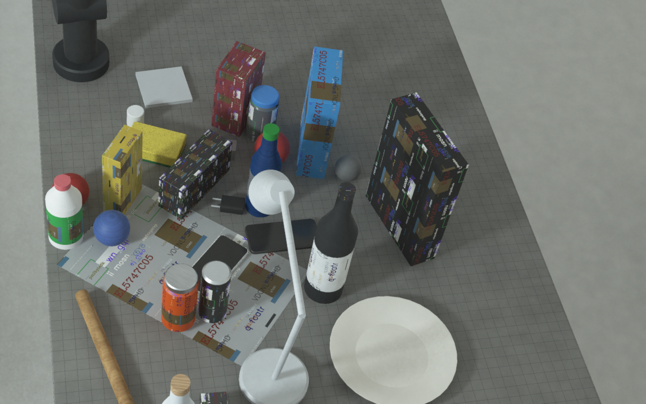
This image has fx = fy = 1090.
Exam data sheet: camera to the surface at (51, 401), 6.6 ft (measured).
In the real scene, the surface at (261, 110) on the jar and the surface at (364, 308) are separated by 1.1 ft, point to point.
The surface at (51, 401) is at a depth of 6.6 ft.
